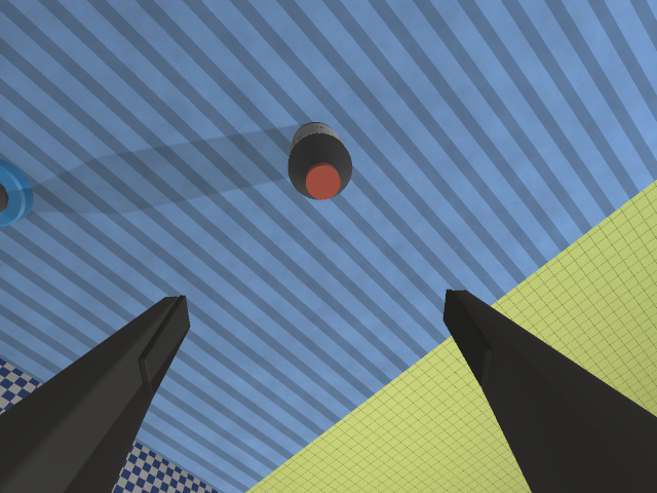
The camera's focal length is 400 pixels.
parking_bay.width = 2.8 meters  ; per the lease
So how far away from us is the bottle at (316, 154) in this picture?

0.373 meters

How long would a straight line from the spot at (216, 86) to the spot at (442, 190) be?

0.334 meters

